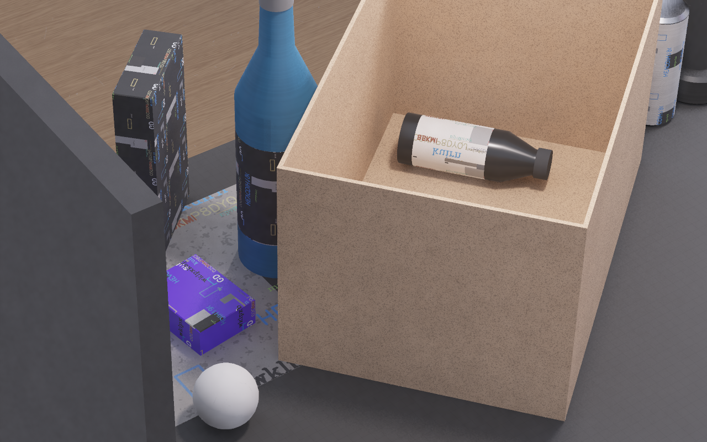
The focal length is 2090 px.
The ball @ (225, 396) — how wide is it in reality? ~0.06 m
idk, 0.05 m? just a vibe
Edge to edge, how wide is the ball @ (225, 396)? ~0.06 m
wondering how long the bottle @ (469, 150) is ~0.15 m
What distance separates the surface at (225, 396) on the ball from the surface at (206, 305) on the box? ~0.14 m
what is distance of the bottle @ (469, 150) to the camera ~2.03 m
